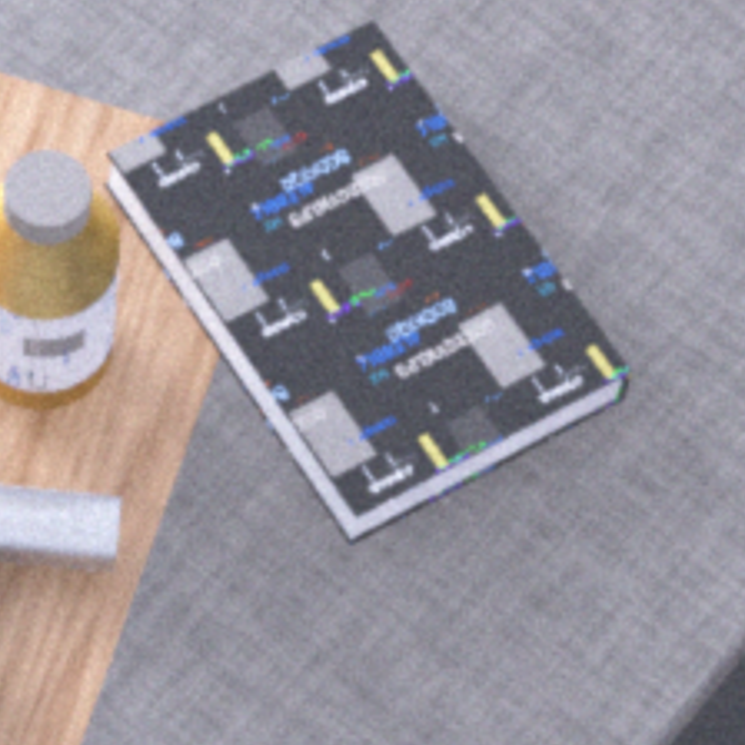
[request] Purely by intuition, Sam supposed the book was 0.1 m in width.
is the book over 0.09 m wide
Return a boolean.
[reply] True
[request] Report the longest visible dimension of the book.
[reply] 0.17 m.
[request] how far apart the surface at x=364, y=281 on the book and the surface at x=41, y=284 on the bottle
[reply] 0.14 m.
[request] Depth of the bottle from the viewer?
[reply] 1.44 m.
